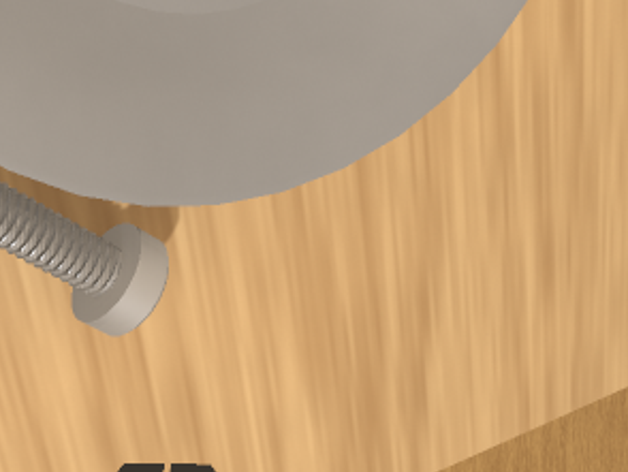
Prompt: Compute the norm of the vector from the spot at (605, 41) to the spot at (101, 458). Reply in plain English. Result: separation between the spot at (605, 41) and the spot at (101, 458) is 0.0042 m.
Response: About 0.219 m, going by the photo. Is 0.0042 m a typo?

